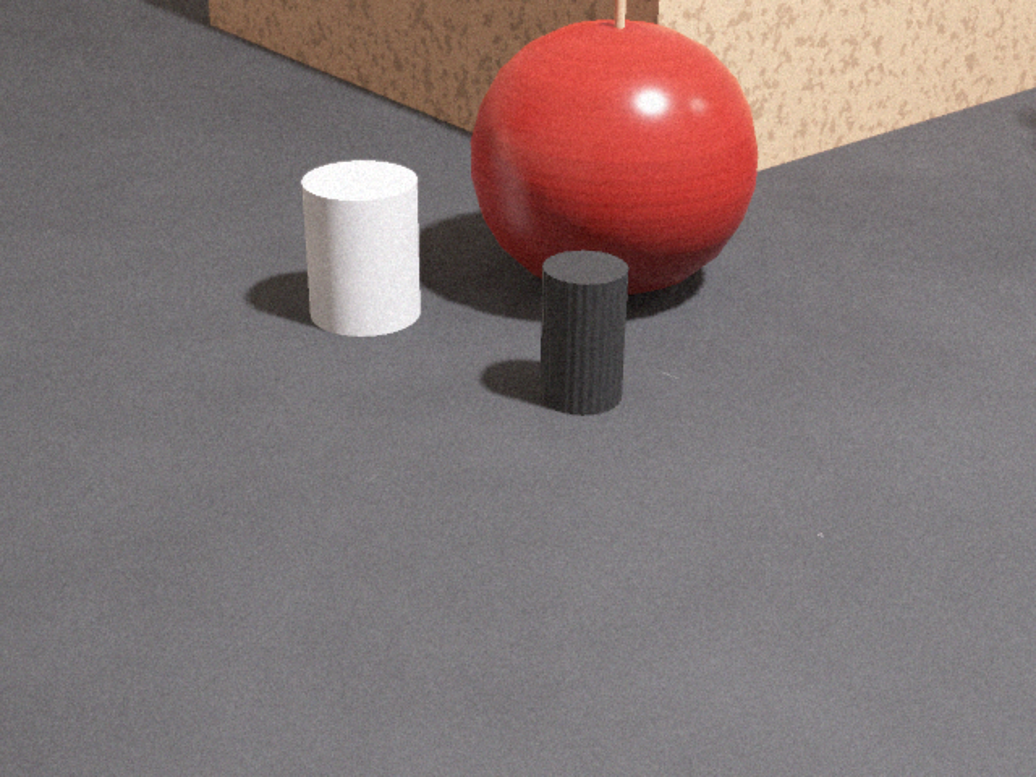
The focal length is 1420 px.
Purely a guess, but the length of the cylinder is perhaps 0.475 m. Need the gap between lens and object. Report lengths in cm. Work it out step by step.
Actual span ≈ 4.1 cm
Edges: (359, 162), (363, 335)
Apparent span = √((363 − 359)² + (335 − 162)²) = 173 px
Depth = focal length × actual span ÷ apparent span = 1420 × 4.1 ÷ 173 = 33.7 cm
